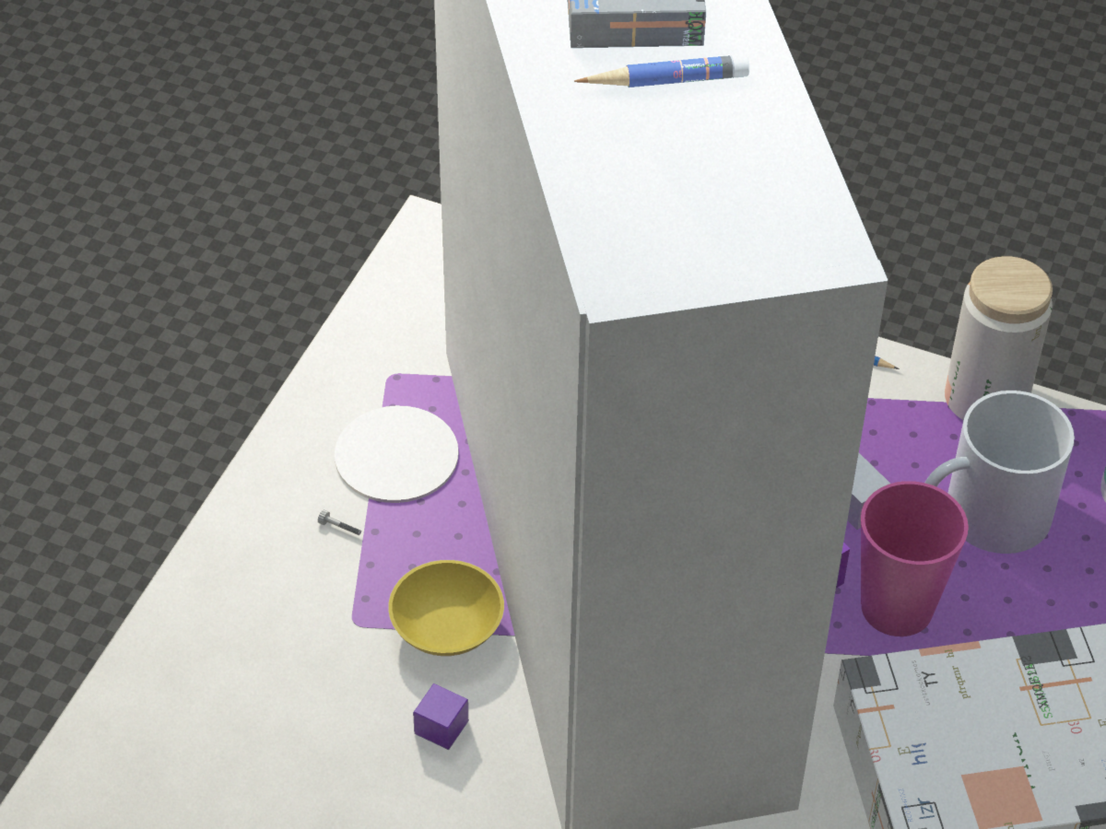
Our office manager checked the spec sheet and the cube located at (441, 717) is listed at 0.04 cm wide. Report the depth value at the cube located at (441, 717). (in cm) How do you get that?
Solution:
0.04 cm can't be right, so I'll go by the picture.
True size ≈ 3.9 cm
Opposite edges: (418, 705), (464, 727)
Size in the image = sqrt((464 - 418)^2 + (727 - 705)^2) = 51 px
Focal length ≈ 2340 px
Distance from the camera = focal length * true size / size in the image = 2340 * 3.9 / 51 = 178.9 cm
